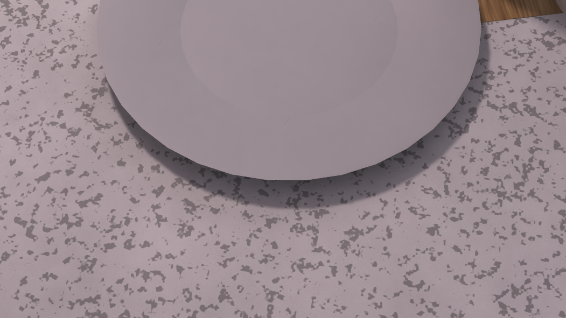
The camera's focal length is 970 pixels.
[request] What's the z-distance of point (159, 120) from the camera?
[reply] 61.9 cm.
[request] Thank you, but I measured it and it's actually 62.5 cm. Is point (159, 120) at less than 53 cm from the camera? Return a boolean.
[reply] False
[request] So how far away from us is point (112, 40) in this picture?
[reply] 65.8 cm.
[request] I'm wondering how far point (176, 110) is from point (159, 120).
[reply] 1.4 cm.
